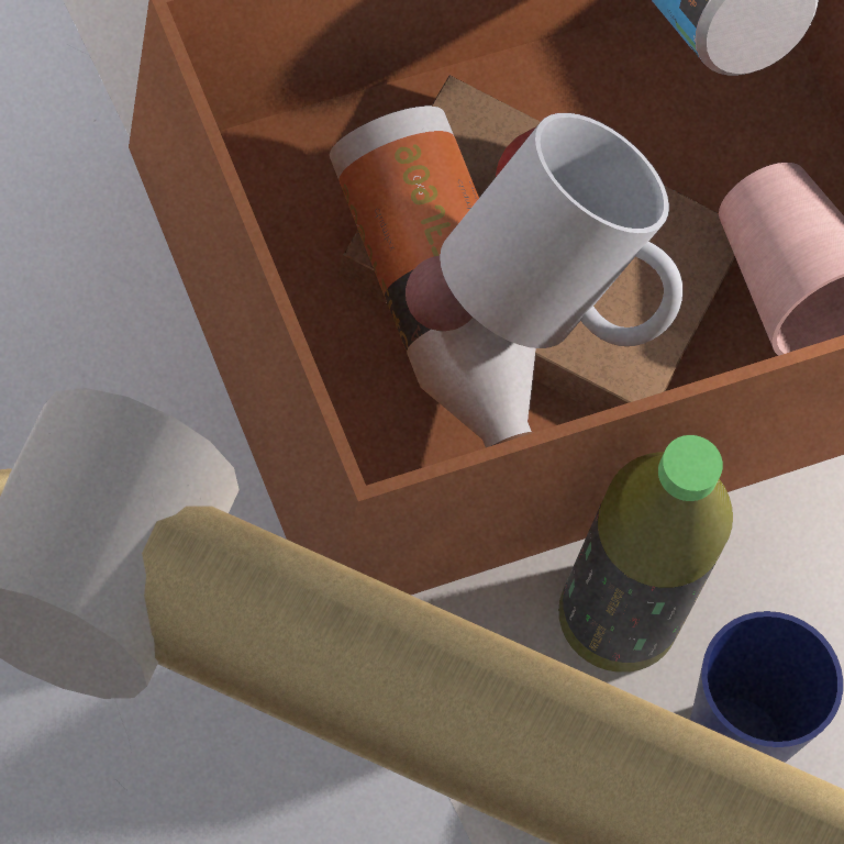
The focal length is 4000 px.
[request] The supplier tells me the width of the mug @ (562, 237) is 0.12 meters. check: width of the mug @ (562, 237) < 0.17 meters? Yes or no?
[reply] yes
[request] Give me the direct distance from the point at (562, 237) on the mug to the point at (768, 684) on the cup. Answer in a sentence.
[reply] I get 0.28 meters.
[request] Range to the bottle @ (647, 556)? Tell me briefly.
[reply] 2.07 meters.
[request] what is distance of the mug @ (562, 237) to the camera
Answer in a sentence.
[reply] The camera is 2.08 meters from the mug @ (562, 237).
